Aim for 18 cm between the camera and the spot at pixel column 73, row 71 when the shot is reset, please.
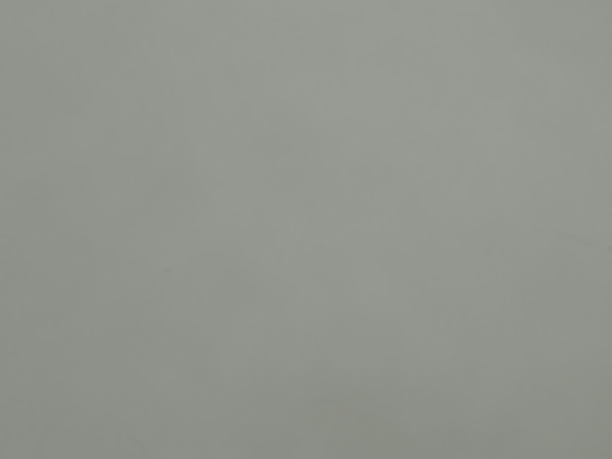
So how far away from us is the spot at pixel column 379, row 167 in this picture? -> 20.1 cm
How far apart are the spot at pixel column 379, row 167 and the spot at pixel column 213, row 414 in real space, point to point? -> 7.7 cm
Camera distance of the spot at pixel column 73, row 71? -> 20.3 cm
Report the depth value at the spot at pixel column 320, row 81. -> 19.6 cm
